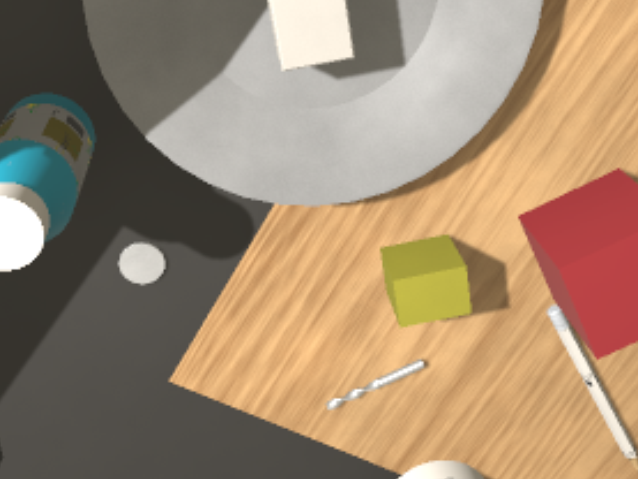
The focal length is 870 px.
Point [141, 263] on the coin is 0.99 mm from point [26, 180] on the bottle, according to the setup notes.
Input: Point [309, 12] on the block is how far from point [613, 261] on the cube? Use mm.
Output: Around 181 mm
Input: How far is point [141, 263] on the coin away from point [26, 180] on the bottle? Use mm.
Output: 0.99 mm can't be right. It looks like about 123 mm.
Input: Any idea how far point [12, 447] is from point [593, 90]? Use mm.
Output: Around 361 mm
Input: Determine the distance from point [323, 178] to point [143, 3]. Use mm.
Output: Around 116 mm
